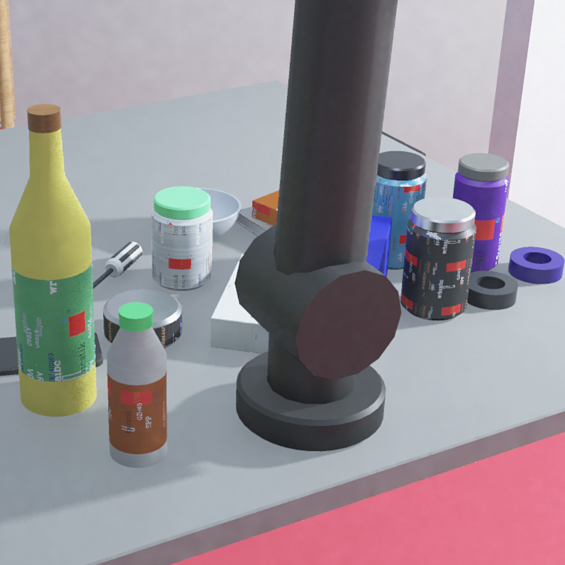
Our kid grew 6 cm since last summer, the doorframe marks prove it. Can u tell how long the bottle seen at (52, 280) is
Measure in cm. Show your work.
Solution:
Distance ≈ 114.7 cm
Edges: (45, 103), (57, 416)
Span in pixels = √((57 - 45)² + (416 - 103)²) = 313 px
Focal length ≈ 1230 px
Actual span = distance · span in pixels / focal length = 114.7 · 313 / 1230 = 29.2 cm
